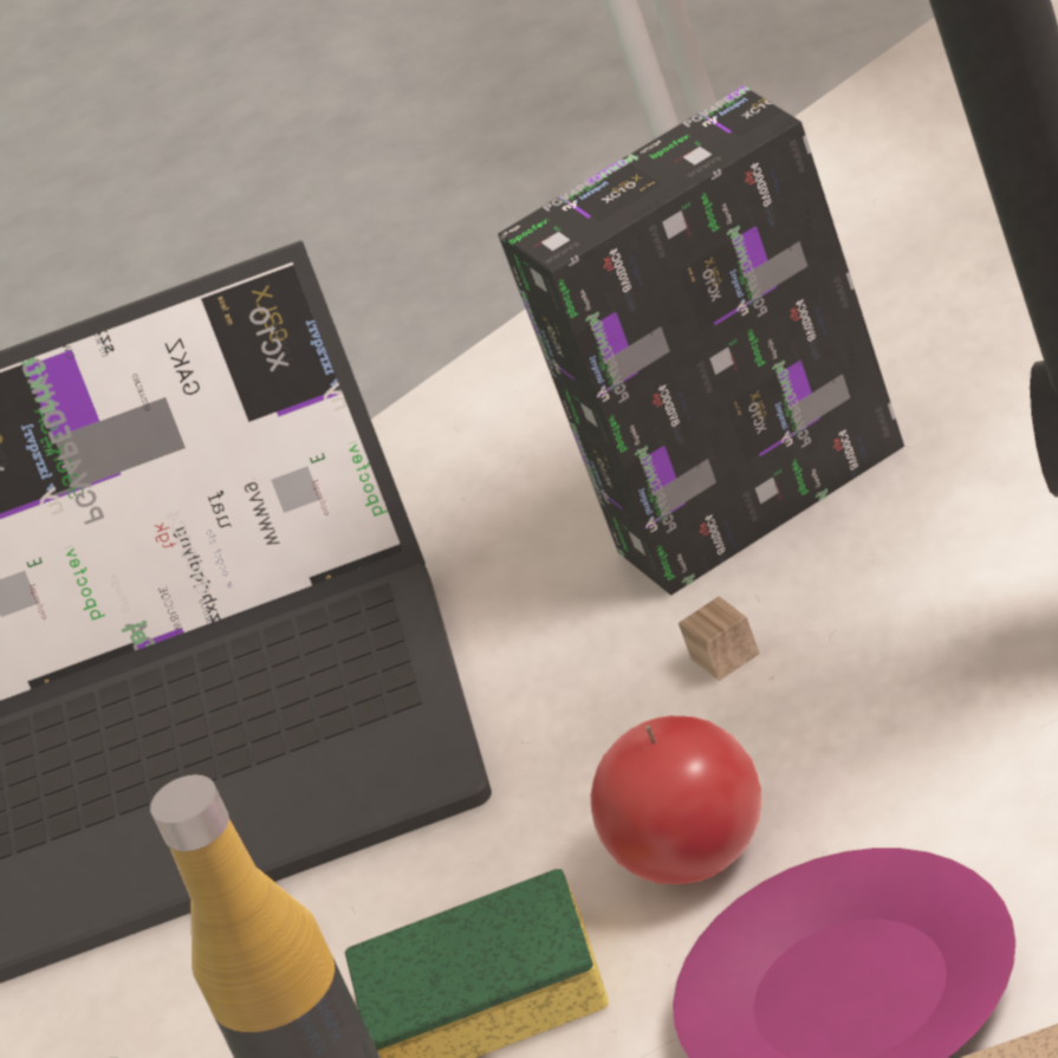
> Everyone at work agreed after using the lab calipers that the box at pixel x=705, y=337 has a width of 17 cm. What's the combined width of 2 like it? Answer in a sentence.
That would be 34 cm.
